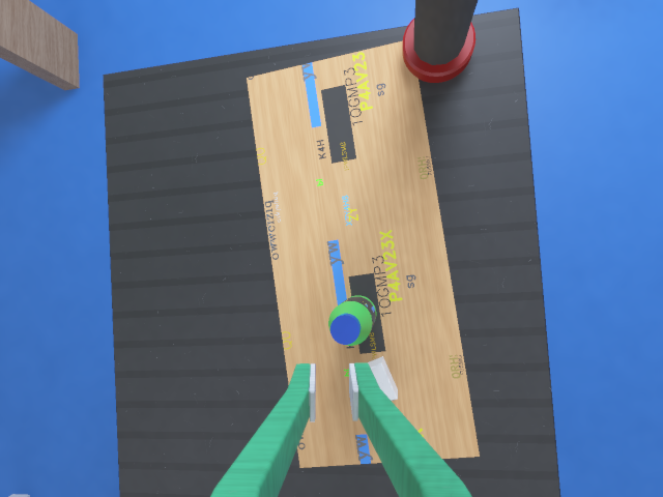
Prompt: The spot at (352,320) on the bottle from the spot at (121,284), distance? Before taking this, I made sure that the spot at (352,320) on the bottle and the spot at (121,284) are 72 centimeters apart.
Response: 72 centimeters

